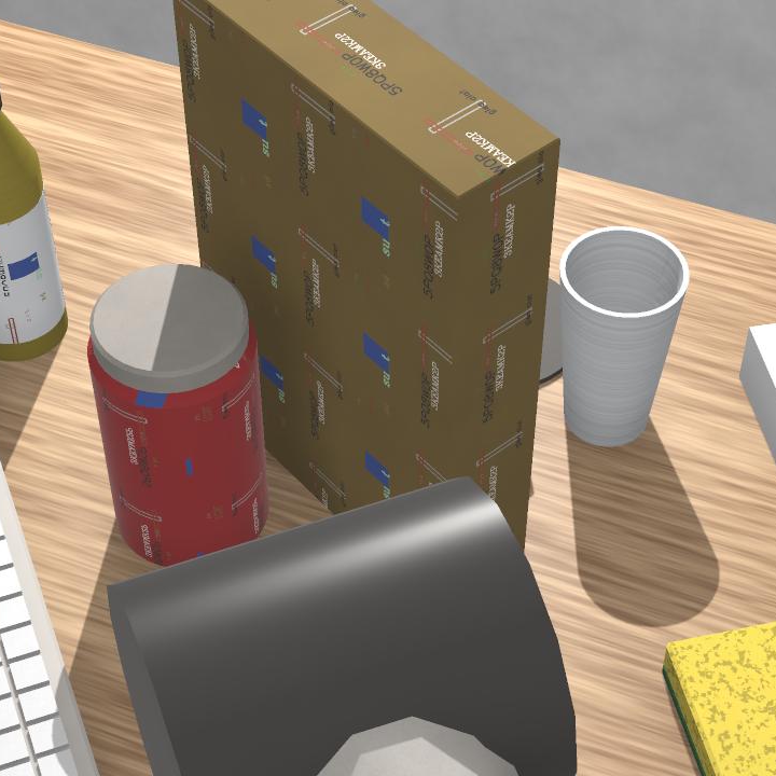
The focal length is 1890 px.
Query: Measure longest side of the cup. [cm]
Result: 12.1 cm.
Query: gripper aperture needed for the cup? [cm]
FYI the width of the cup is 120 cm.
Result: It looks closer to 5.8 cm, so I'd double-check that 120 cm.
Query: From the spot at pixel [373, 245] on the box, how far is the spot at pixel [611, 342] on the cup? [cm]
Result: 19.3 cm.
